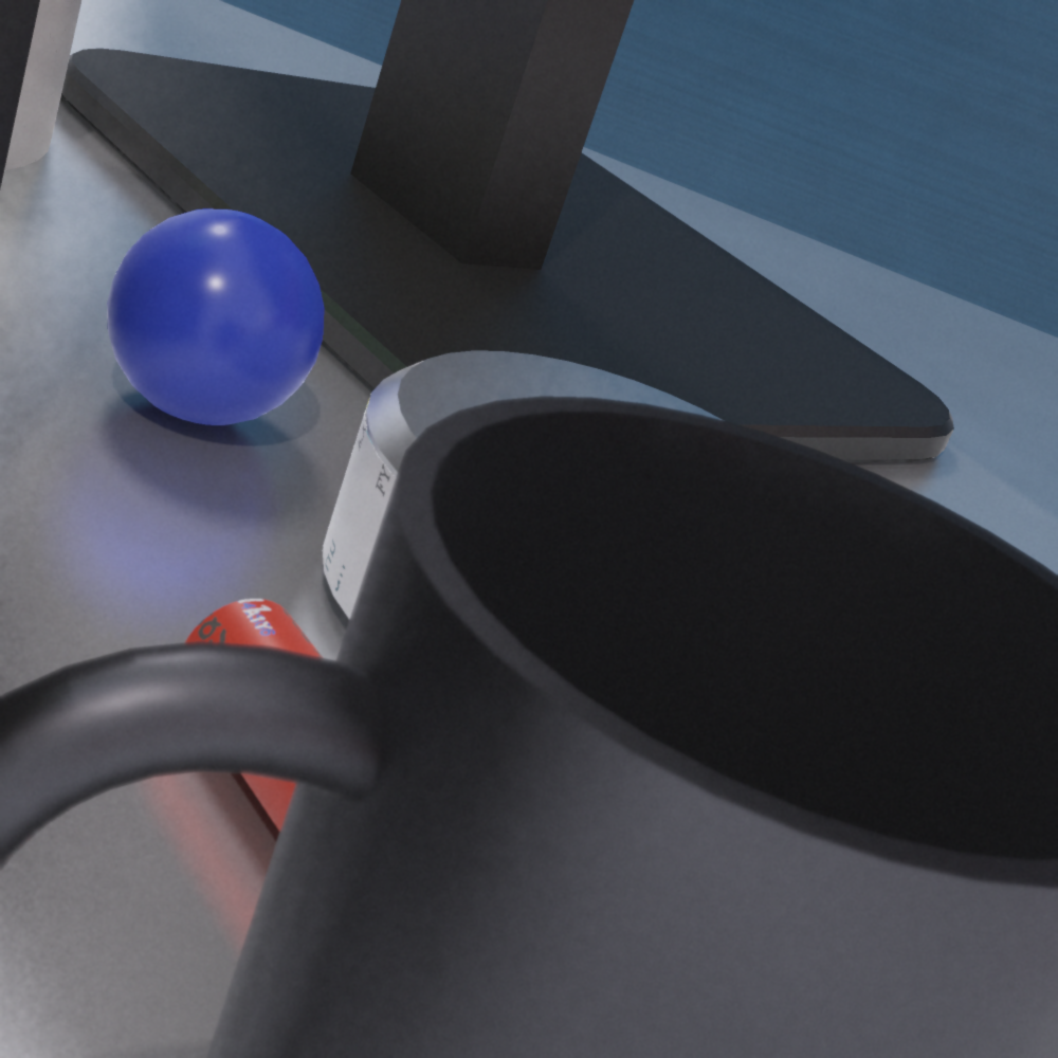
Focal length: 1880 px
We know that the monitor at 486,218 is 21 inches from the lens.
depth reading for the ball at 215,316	15.3 inches.
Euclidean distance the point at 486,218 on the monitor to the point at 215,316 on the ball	6.3 inches.
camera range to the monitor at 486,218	21 inches.
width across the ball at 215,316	1.8 inches.
